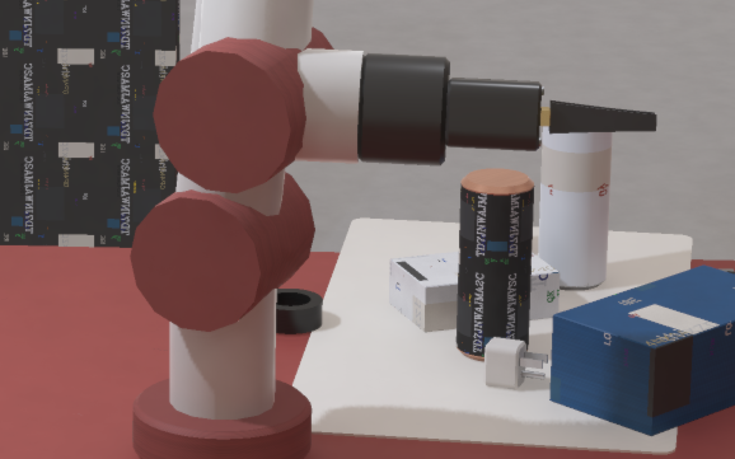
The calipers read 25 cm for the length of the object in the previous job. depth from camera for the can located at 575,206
289 cm.
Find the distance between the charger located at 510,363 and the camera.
269 cm.
